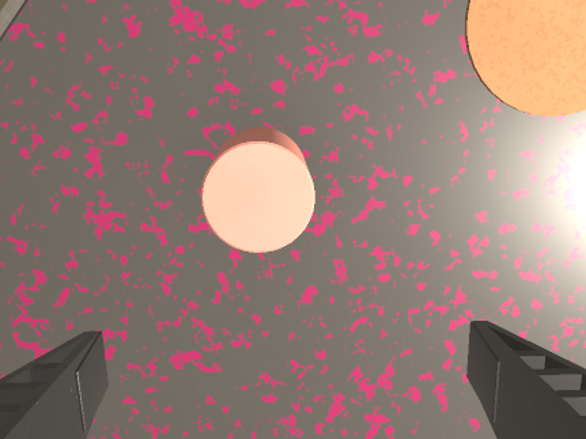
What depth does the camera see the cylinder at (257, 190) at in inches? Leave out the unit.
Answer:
10.5
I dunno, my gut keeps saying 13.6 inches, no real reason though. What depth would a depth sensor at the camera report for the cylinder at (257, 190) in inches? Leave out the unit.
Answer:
10.5
